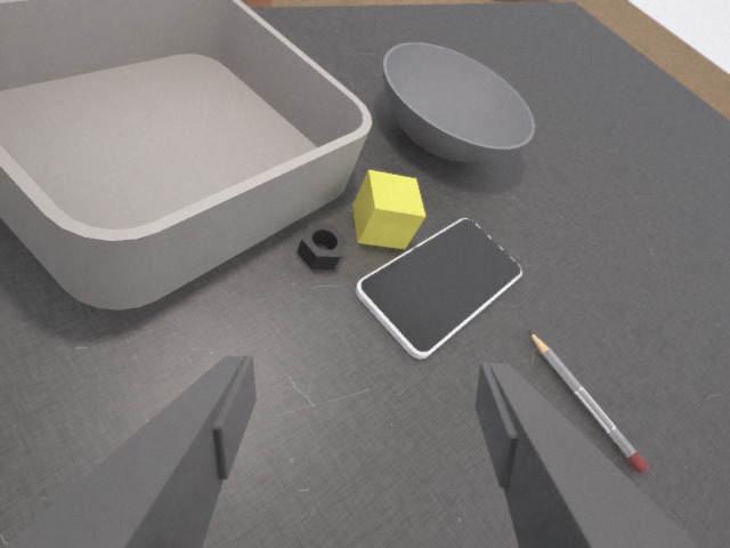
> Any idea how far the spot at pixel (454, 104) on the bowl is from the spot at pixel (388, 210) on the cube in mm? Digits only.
266
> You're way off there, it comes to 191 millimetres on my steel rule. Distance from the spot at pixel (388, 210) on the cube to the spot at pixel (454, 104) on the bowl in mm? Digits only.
191
